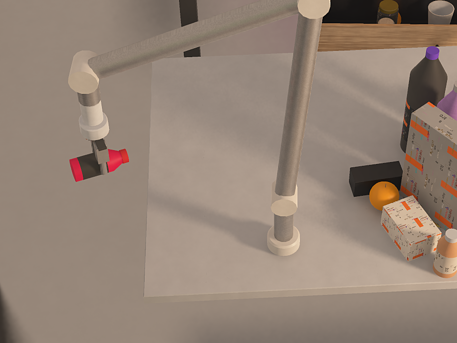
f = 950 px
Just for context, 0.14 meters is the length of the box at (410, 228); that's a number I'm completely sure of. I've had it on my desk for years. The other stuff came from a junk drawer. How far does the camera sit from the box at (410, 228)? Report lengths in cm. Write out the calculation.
True span = 14.0 cm (from the question)
Edges: (392, 202), (428, 253)
Span in pixels = sqrt((428 - 392)^2 + (253 - 202)^2) = 62 px
Depth = focal length * true span / span in pixels = 950 * 14.0 / 62 = 214.5 cm
